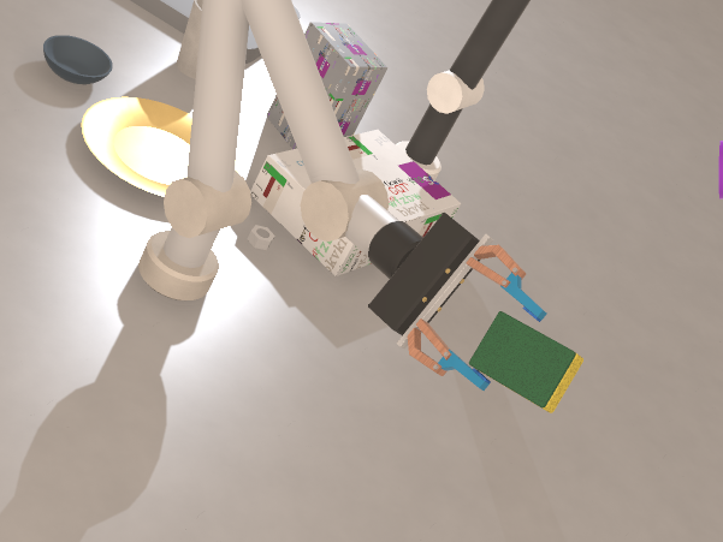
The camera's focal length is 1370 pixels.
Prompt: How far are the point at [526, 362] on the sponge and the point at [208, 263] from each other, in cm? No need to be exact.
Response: approx. 41cm

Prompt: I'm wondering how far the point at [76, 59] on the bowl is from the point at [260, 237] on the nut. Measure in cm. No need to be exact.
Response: approx. 35cm

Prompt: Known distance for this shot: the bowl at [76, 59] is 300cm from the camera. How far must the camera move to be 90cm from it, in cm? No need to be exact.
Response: 210cm

